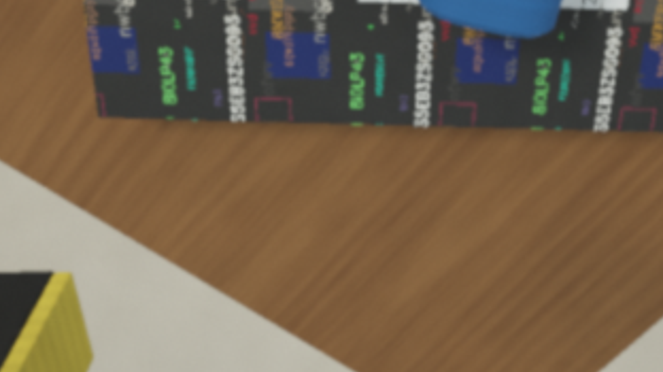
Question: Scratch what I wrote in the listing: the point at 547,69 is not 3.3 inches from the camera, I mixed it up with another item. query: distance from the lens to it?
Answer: approximately 11.8 inches

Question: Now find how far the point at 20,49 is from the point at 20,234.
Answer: approximately 49.1 inches

